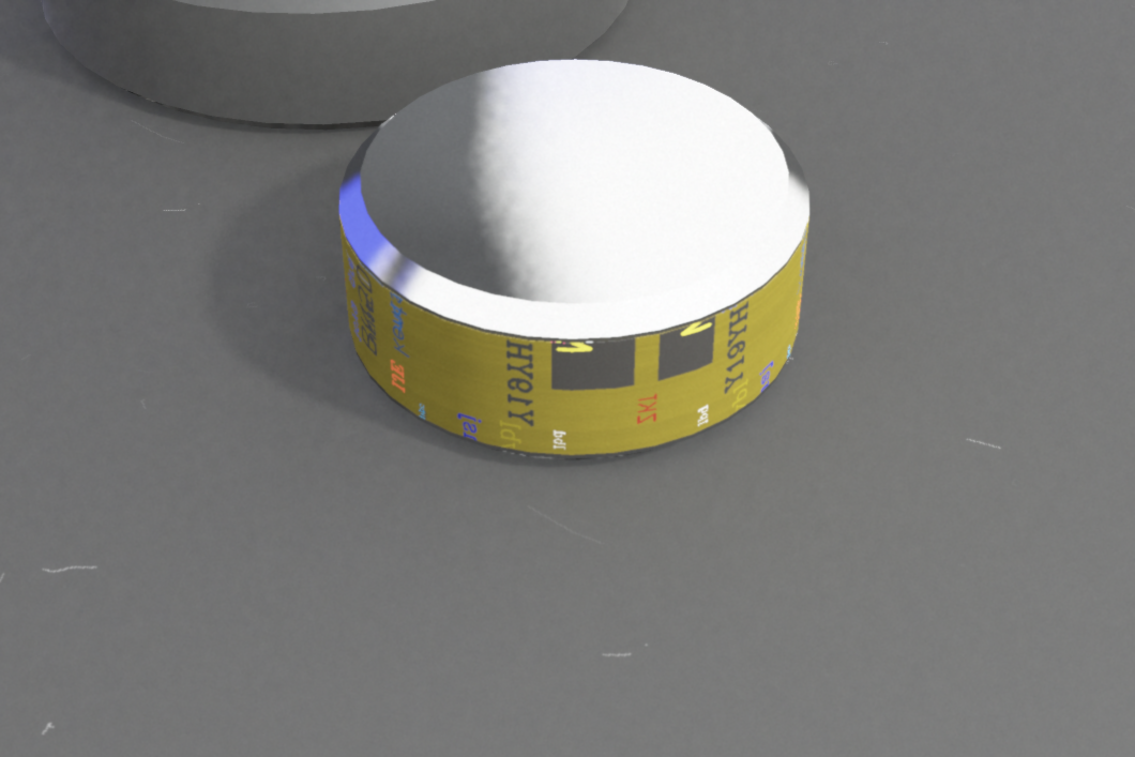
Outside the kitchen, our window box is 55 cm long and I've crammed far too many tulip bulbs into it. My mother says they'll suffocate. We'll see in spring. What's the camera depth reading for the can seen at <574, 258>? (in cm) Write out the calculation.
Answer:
Physical size ≈ 8.1 cm
Opposite edges: (344, 260), (804, 260)
Size in pixels = 804 − 344 = 460 px
Focal length ≈ 1980 px
Distance from the camera = focal length × physical size / size in pixels = 1980 × 8.1 / 460 = 34.9 cm
